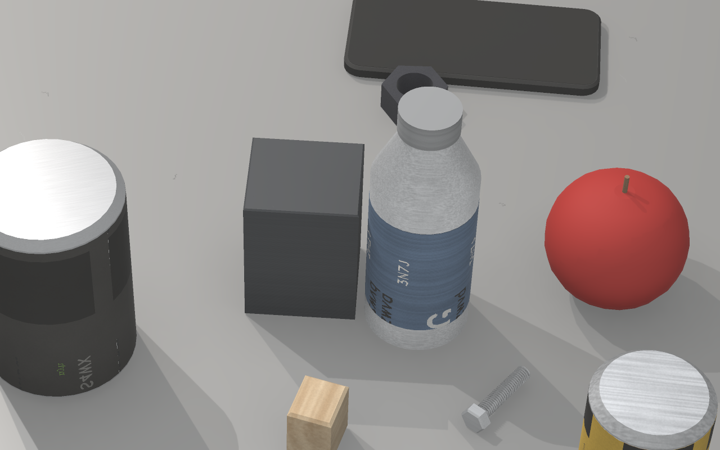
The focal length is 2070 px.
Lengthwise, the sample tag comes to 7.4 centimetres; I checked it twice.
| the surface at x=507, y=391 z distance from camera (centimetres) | 100.8 |
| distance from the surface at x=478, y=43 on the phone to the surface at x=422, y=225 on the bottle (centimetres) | 24.3 |
